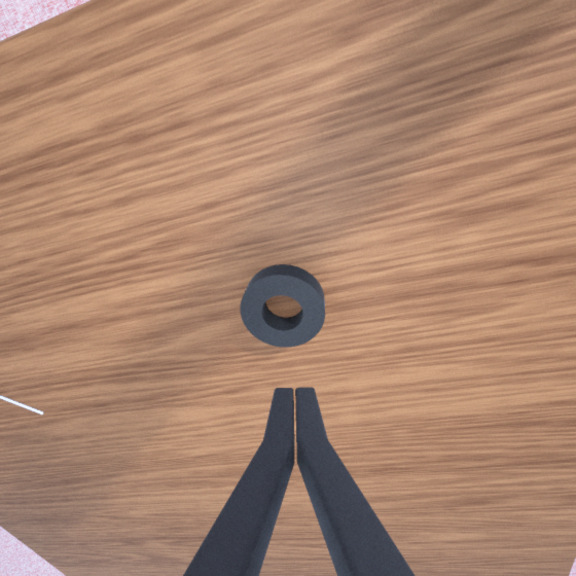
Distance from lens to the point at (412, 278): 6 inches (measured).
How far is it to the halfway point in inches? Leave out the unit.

3

